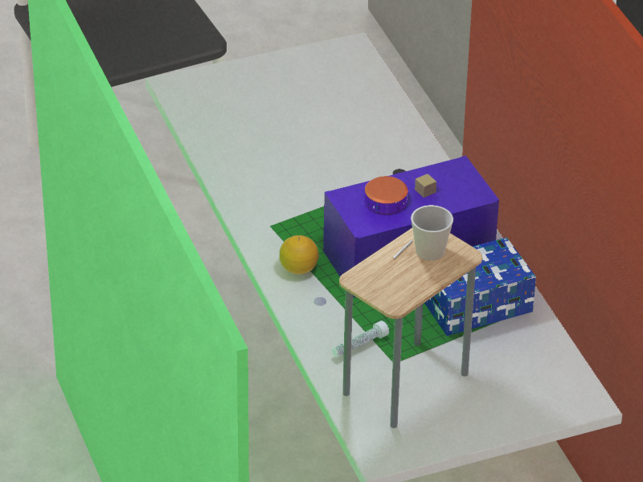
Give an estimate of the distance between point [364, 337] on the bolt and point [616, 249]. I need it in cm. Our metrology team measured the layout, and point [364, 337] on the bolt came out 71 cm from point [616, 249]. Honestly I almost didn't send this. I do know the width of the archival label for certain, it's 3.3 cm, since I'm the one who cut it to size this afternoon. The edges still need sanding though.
71
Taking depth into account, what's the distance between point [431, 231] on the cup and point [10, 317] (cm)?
190
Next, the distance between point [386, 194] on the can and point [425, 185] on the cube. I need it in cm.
9
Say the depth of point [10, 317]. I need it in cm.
617
